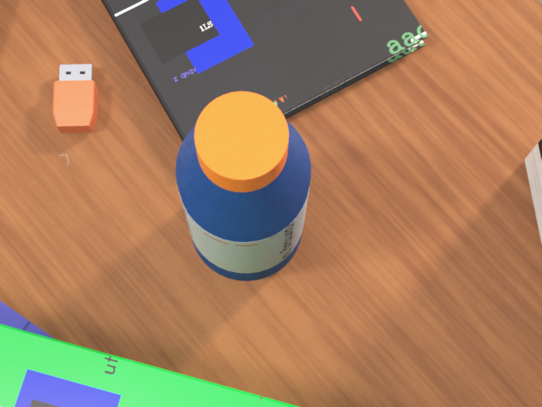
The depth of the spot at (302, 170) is 330mm.
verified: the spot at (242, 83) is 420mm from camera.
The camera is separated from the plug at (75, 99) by 416mm.
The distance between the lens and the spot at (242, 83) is 420mm.
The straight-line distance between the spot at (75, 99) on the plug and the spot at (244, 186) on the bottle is 137mm.
